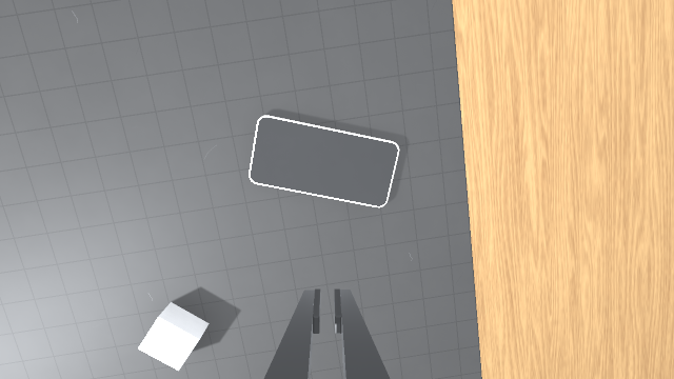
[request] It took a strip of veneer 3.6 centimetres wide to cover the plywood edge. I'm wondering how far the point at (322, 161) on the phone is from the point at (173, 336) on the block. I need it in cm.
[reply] ~24.3 centimetres
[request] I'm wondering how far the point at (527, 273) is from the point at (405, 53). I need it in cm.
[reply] ~131.2 centimetres
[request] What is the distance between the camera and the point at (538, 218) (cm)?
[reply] ~133 centimetres
